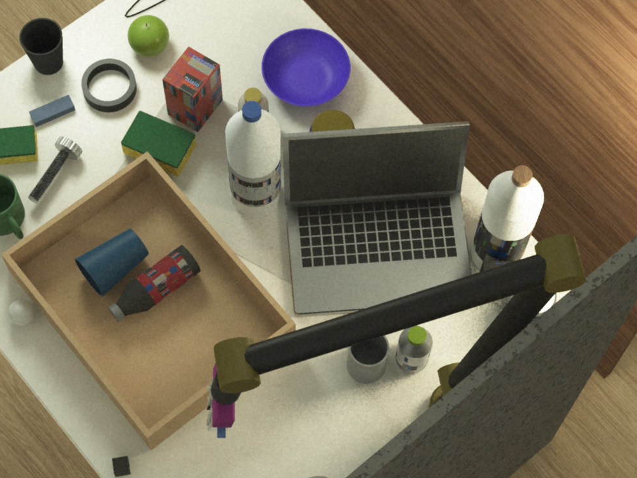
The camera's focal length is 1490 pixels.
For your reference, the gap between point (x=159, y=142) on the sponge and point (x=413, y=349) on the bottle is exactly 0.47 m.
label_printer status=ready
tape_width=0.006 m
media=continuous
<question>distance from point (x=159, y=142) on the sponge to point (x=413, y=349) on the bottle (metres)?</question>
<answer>0.47</answer>
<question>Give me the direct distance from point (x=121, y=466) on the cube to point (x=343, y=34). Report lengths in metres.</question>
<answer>1</answer>
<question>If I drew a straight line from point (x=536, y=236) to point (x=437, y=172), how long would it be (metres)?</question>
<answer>0.49</answer>
